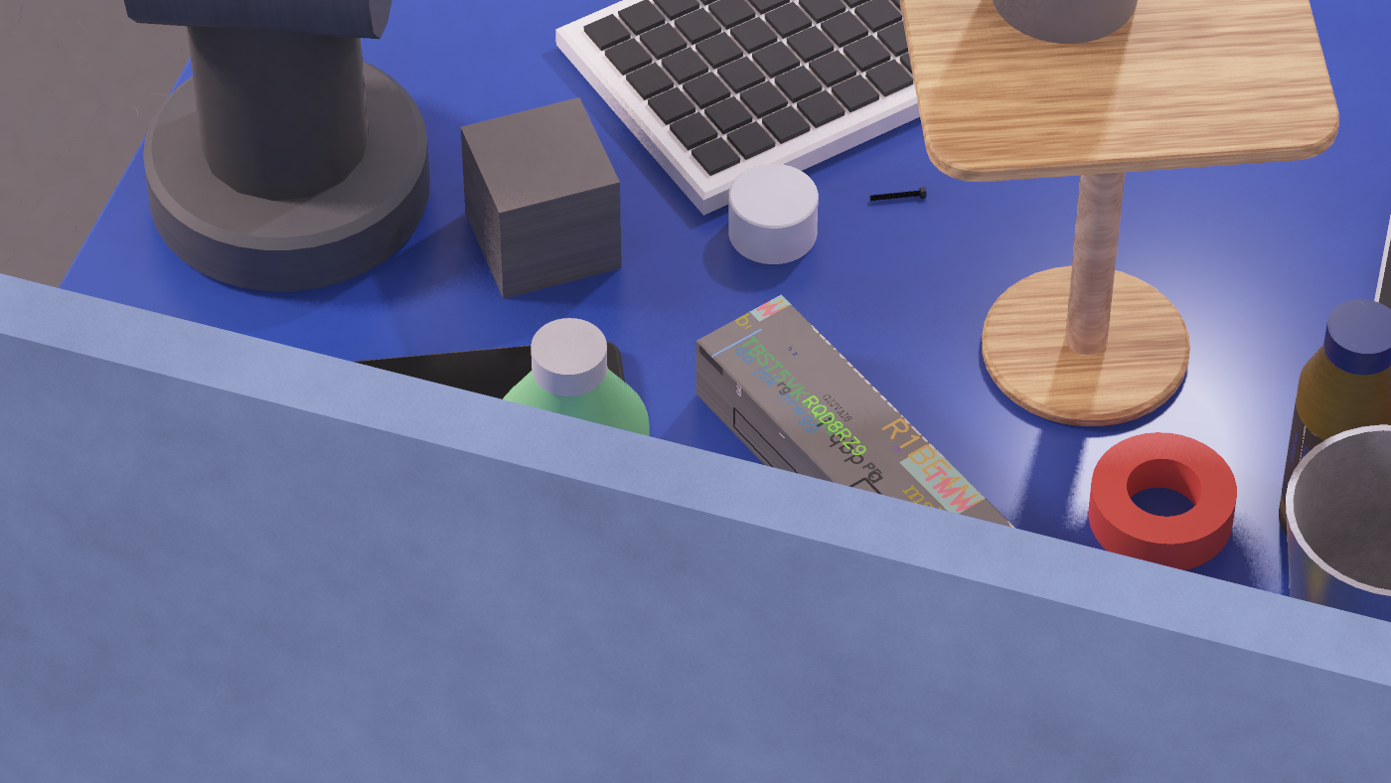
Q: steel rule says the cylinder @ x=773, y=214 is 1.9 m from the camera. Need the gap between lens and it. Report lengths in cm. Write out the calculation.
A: Distance ~ 190.0 cm (given)
Answer: 190.0 cm
